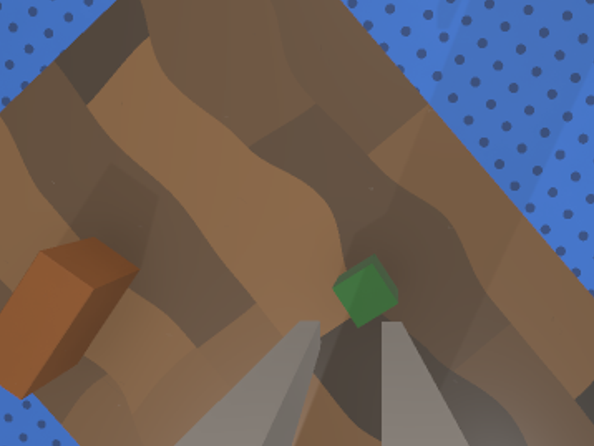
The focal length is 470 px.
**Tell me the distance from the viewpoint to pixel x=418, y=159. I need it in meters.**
Pixel x=418, y=159 sits about 0.263 meters away.

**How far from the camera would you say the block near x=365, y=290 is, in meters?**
About 0.254 meters from the camera.

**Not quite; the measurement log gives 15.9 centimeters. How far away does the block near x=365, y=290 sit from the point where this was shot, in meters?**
Using the given value, 0.159 meters.

